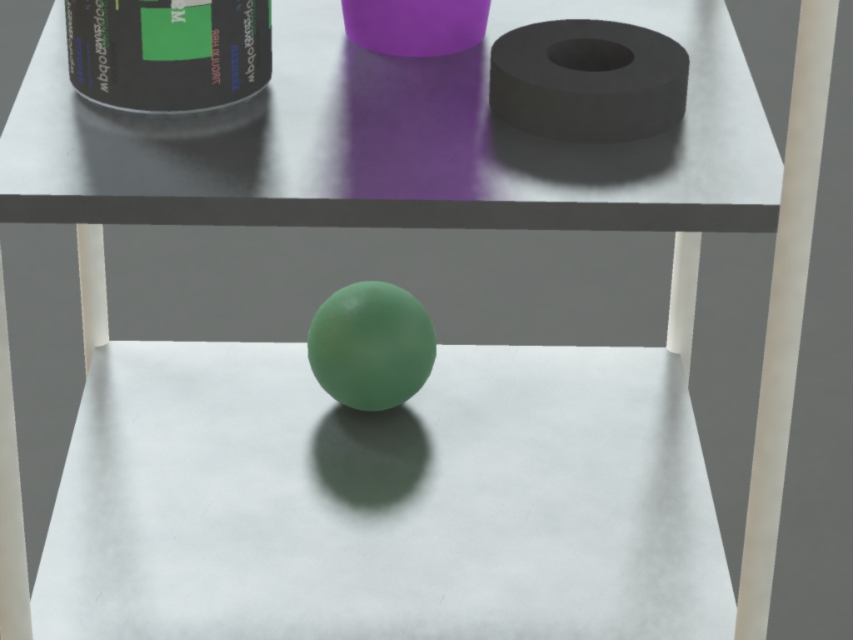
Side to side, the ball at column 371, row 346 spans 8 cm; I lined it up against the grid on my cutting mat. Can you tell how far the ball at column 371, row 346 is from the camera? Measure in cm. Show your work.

Actual size: about 8.0 cm (as stated)
Endpoints: (307, 345), (436, 345)
Size in pixels = 436 - 307 = 129 px
Focal length: about 2200 px
Distance from the camera = focal length * actual size / size in pixels = 2200 * 8.0 / 129 = 136.4 cm
